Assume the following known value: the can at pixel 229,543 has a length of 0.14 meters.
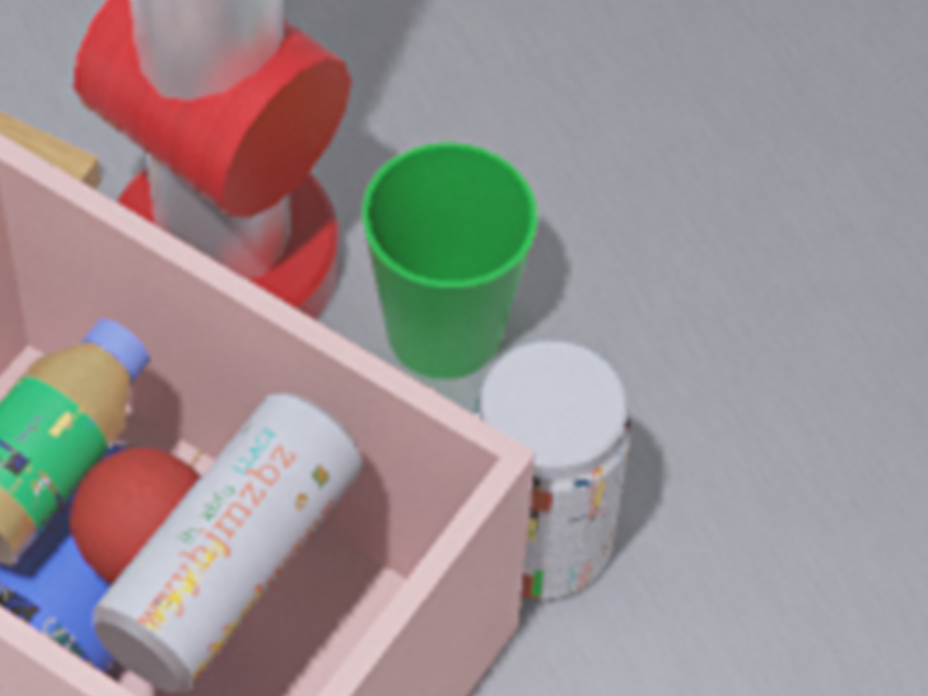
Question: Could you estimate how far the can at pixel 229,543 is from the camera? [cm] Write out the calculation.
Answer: Actual size = 14.0 cm (your figure)
Edges: (129, 665), (330, 414)
Size in the image = sqrt((330 - 129)^2 + (665 - 414)^2) = 322 px
Focal length: about 2910 px
Depth = focal length * actual size / size in the image = 2910 * 14.0 / 322 = 126.5 cm
